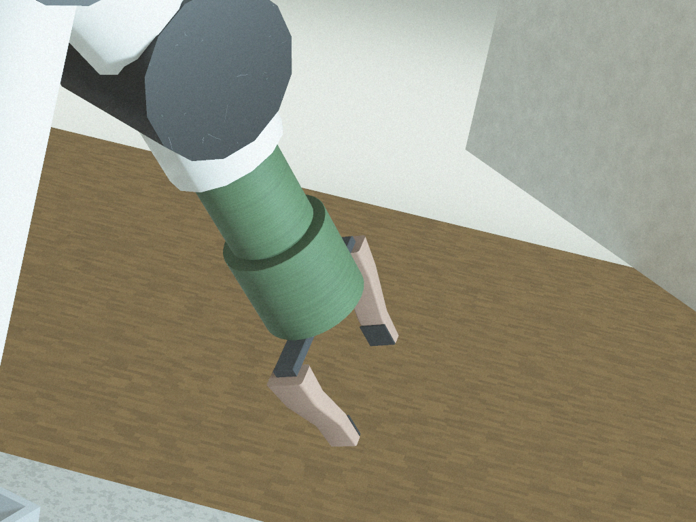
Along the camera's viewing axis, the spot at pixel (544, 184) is 588 centimeters out.
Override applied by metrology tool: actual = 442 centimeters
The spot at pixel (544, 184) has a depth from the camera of 442 centimeters.
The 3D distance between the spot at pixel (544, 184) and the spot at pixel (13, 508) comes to 366 centimeters.
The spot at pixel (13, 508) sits 88 centimeters from the camera.
